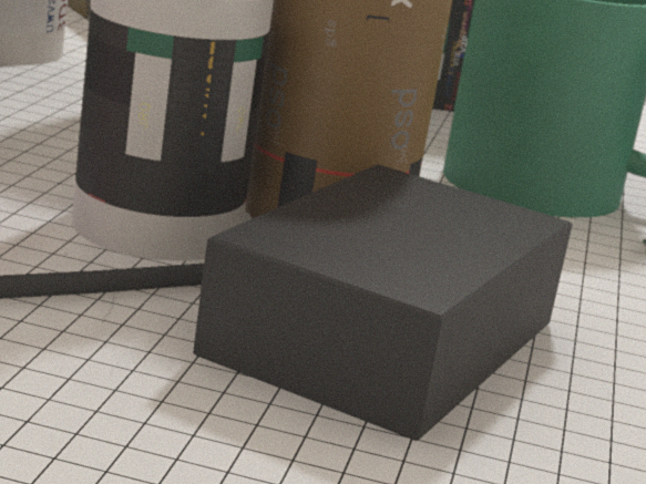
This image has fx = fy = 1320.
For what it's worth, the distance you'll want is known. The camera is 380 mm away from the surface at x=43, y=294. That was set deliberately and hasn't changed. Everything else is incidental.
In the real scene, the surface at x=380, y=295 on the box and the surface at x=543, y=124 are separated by 206 mm, point to point.
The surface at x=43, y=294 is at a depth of 380 mm.
